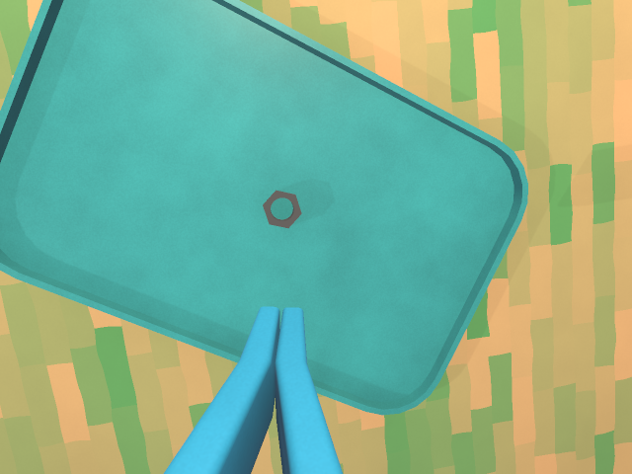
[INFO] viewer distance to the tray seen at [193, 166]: 18.4 centimetres
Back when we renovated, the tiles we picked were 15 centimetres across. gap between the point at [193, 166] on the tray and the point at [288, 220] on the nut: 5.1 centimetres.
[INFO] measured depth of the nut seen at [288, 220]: 18.2 centimetres
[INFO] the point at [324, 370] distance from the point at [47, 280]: 13.7 centimetres
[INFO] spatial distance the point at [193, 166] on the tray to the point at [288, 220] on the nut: 5.1 centimetres
